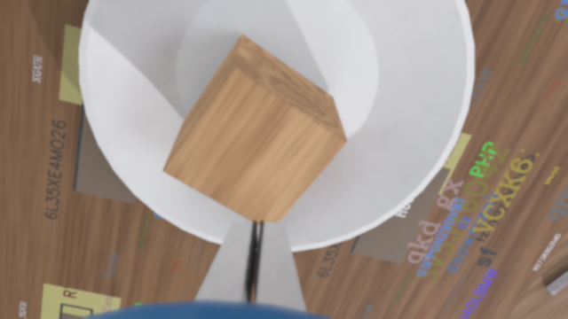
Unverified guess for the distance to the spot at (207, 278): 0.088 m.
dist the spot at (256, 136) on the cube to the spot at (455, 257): 0.159 m
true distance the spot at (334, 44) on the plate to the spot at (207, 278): 0.132 m
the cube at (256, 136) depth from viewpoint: 0.175 m
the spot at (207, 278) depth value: 0.112 m
